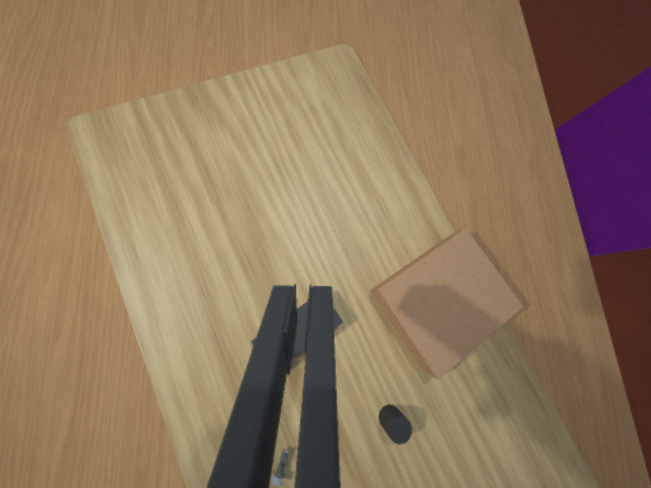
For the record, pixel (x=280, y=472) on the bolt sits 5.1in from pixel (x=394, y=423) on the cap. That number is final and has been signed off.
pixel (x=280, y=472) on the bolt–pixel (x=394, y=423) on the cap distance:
5.1in.
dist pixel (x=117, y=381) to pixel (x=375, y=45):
23.1in.
